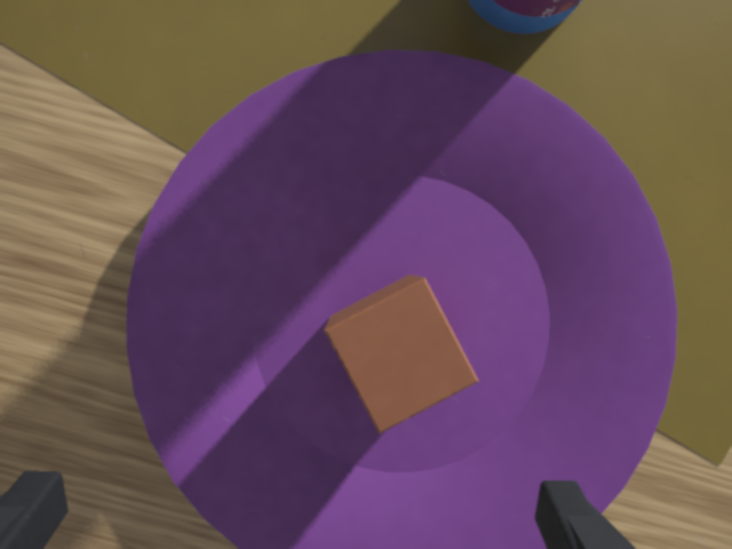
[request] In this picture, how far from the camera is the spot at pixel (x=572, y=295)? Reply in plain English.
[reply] The camera is 21.4 cm from the spot at pixel (x=572, y=295).
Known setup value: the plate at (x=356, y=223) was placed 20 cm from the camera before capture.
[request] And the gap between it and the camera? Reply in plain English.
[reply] 20 cm from the camera.
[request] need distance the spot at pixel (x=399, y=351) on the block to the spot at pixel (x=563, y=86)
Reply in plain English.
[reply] Straight line: 12.2 cm.
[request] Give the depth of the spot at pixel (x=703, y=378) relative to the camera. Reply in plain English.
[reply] The camera is 20.8 cm from the spot at pixel (x=703, y=378).
